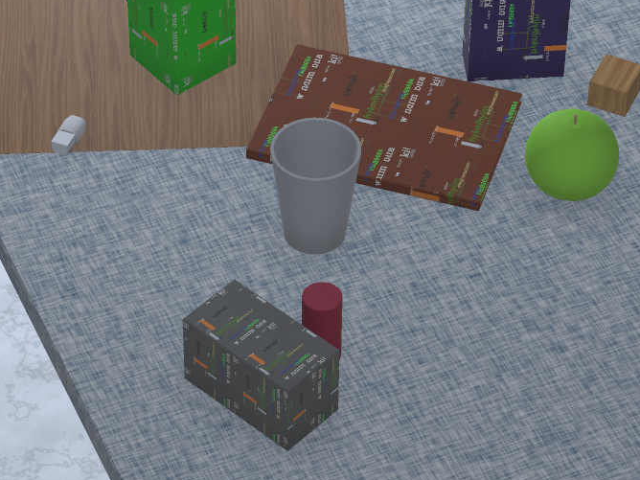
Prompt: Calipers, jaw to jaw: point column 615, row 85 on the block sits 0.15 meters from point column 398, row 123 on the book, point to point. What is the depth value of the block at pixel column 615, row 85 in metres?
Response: About 2 meters.

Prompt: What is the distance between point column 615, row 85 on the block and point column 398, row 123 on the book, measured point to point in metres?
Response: 0.15 meters.

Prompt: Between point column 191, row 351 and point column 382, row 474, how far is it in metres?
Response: About 0.14 meters.

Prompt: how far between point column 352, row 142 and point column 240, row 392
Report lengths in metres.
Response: About 0.19 meters.

